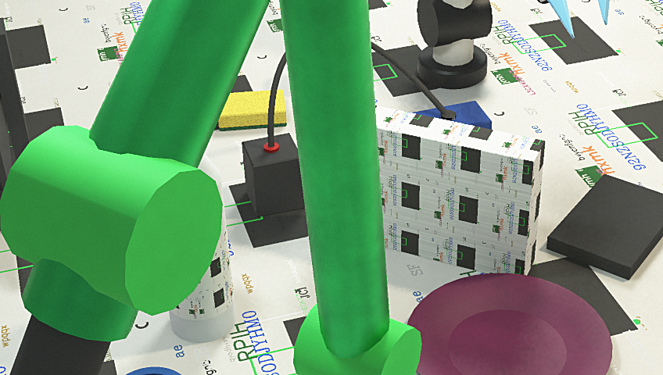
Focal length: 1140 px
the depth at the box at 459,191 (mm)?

Looks like 1539 millimeters.

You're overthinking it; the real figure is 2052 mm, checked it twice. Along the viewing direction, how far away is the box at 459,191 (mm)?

2052 millimeters, going by the figure you gave.

